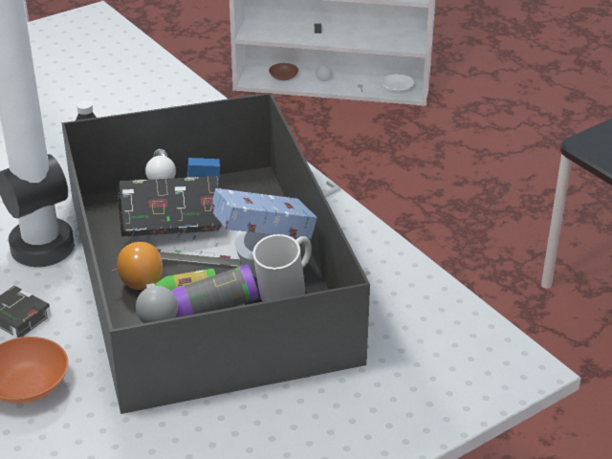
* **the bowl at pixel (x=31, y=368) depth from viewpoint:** 1.92 m
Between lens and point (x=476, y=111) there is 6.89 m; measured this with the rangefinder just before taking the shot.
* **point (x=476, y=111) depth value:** 6.89 m
